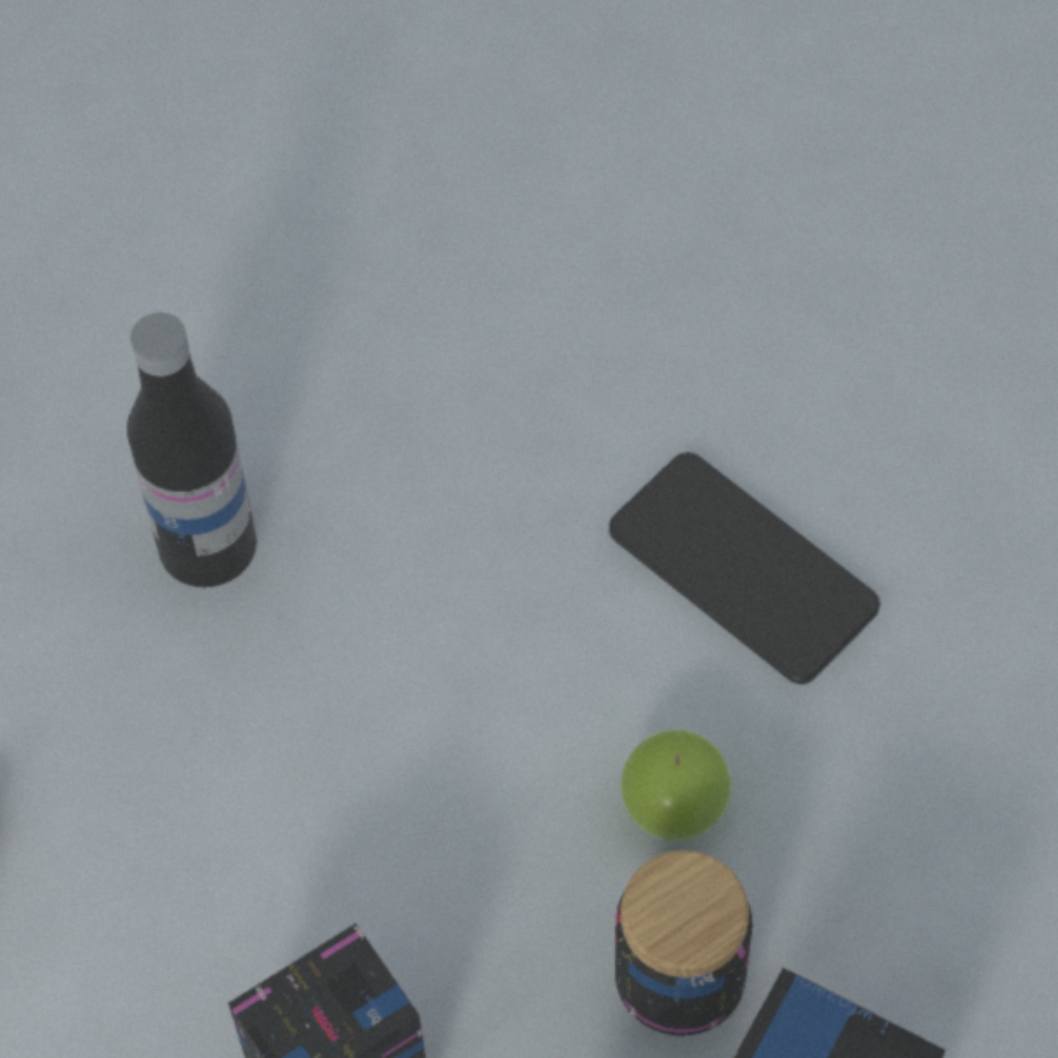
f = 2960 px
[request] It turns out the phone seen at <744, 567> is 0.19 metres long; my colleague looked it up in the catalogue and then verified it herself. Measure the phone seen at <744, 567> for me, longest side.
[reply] 0.19 metres
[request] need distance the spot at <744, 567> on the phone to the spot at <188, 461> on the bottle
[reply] around 0.42 metres
